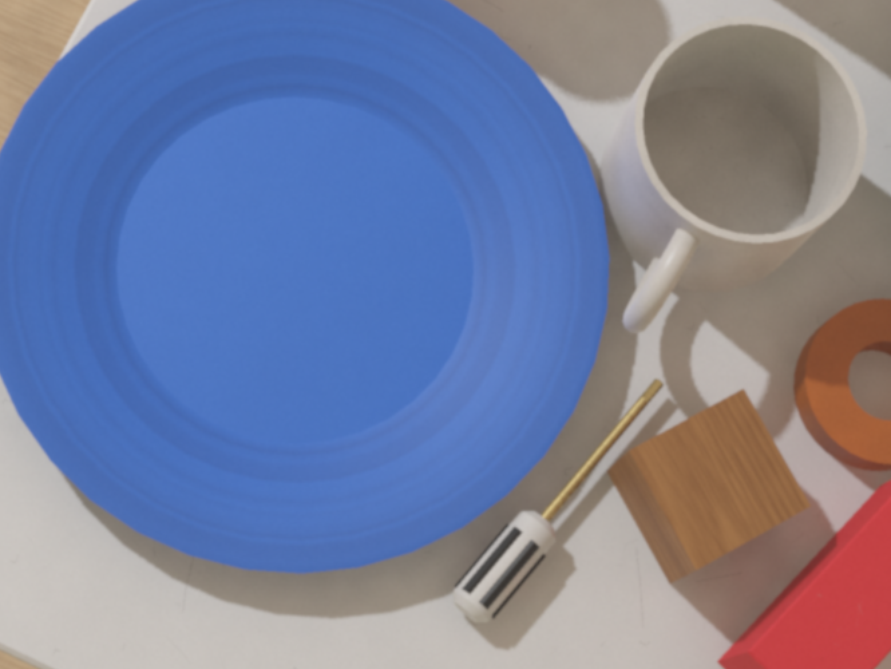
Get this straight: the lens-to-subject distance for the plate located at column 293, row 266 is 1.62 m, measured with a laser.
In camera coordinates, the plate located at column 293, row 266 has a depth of 1.62 m.
